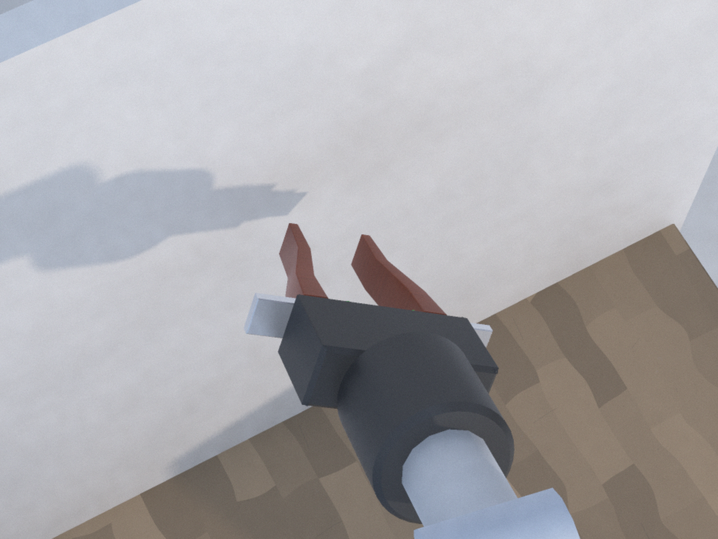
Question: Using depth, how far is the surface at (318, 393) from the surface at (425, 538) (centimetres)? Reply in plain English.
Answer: The distance from the surface at (318, 393) to the surface at (425, 538) is 13 cm.

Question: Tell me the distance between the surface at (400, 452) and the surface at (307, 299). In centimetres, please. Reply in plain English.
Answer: Measured point to point, the surface at (400, 452) and the surface at (307, 299) are 10.6 cm apart.

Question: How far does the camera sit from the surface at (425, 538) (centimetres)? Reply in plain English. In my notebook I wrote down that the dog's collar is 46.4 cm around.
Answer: In camera coordinates, the surface at (425, 538) has a depth of 71 cm.

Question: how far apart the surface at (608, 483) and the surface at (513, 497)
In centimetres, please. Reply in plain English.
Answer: In the real scene, the surface at (608, 483) and the surface at (513, 497) are separated by 54.3 cm, point to point.

